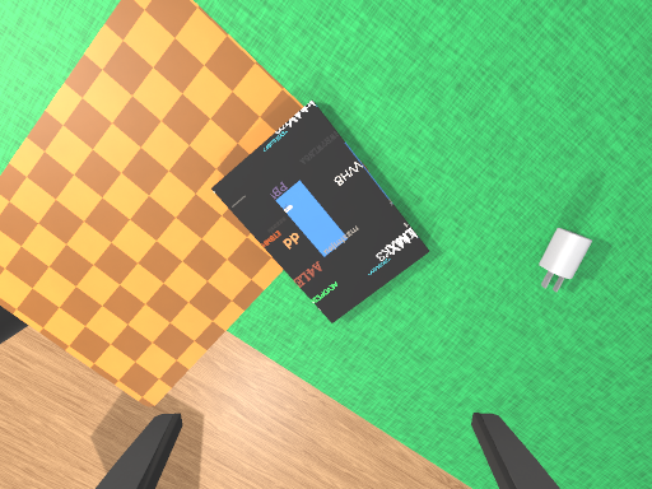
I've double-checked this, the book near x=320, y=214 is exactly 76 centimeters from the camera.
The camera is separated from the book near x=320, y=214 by 76 centimeters.
